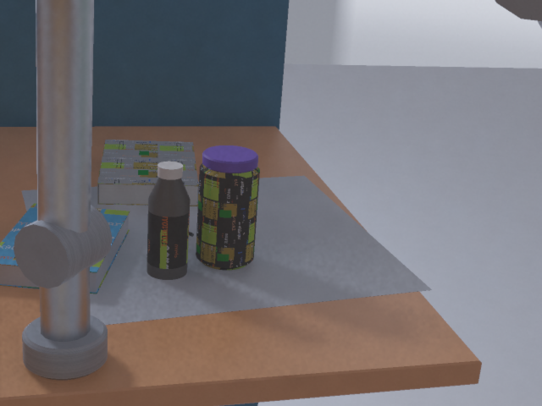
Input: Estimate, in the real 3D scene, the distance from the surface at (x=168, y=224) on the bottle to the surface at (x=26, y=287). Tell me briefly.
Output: roughly 18 centimetres
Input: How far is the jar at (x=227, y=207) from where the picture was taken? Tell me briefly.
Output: About 106.3 centimetres from the camera.
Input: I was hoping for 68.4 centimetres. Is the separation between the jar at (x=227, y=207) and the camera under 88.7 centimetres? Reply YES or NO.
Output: NO.
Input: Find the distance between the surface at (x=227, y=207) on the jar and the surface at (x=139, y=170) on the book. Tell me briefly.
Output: 31.2 centimetres
